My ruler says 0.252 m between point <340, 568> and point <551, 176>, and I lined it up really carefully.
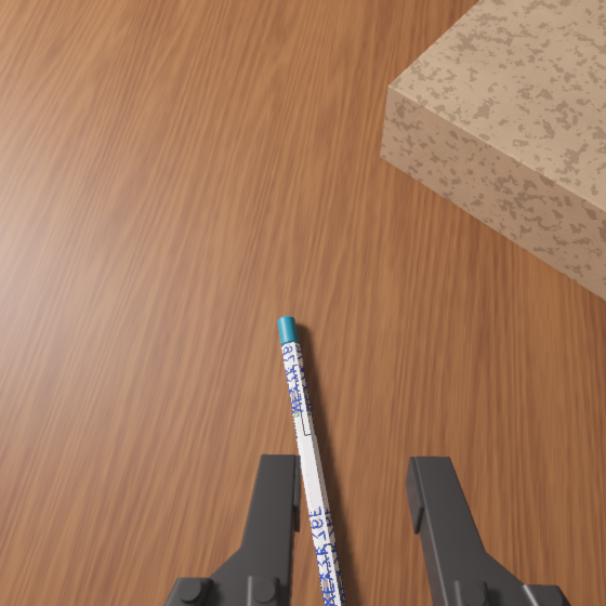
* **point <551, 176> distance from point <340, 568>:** 0.252 m
